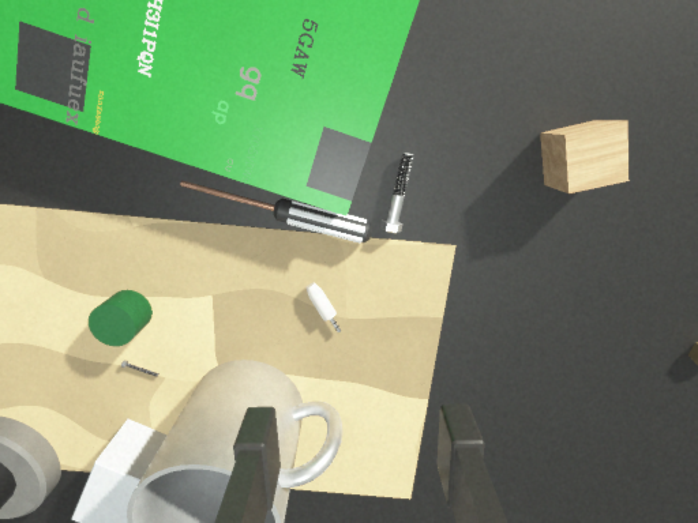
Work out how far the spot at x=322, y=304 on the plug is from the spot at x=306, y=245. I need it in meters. 0.042 m
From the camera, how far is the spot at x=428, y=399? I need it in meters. 0.324 m
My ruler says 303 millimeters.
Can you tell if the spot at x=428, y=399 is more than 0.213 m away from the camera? yep
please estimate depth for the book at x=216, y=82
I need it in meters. 0.21 m
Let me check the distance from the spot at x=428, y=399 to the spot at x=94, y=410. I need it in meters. 0.246 m
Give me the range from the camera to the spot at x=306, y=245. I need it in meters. 0.266 m
